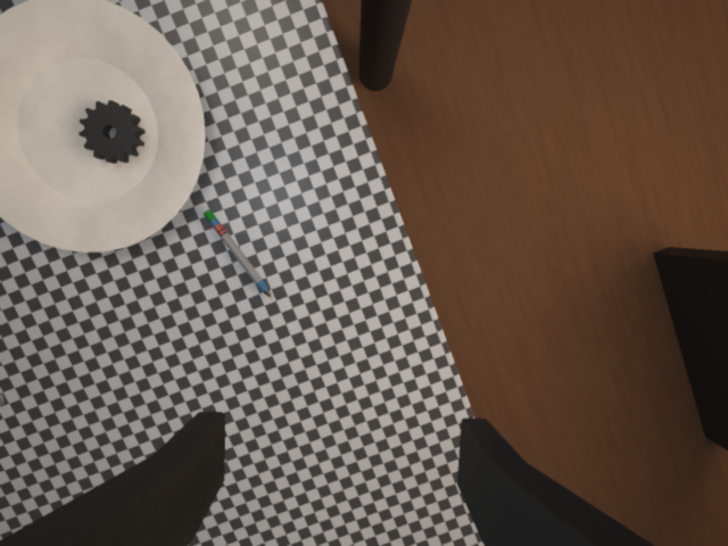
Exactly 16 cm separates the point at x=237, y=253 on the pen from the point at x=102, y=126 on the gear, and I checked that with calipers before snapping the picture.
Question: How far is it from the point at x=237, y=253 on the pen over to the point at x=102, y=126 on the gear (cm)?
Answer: 16 cm

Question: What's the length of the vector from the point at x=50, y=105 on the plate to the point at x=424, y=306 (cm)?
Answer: About 39.4 cm

